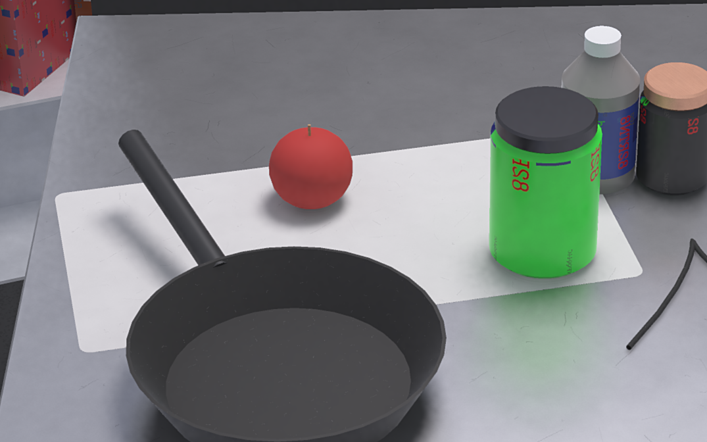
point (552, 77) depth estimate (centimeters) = 209
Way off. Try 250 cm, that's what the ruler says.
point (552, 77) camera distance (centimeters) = 250
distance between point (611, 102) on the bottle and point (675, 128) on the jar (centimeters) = 7
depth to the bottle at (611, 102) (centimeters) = 225
